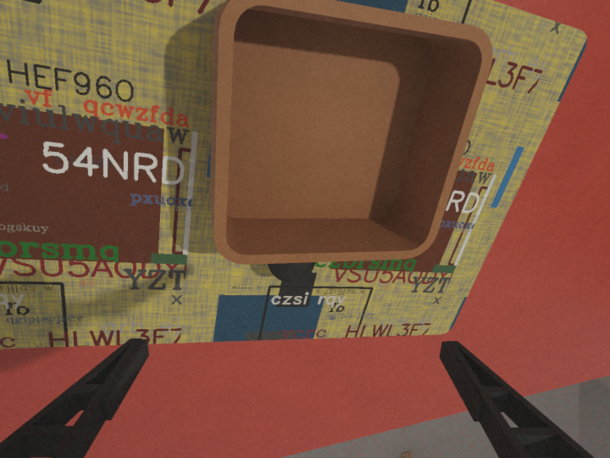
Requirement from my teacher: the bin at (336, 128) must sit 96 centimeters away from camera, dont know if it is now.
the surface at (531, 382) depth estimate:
54.2 centimeters
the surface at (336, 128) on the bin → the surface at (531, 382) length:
49.7 centimeters
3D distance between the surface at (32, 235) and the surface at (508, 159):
39.1 centimeters
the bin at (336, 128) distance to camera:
28.3 centimeters
